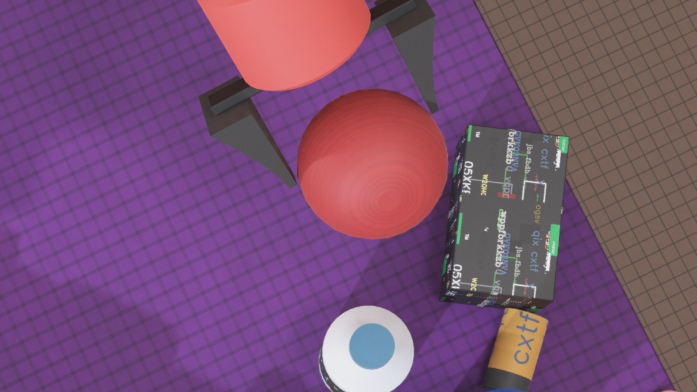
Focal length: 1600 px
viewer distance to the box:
113cm.
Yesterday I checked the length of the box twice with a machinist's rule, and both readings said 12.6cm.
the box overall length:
12.6cm.
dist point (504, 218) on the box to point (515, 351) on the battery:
9.8cm.
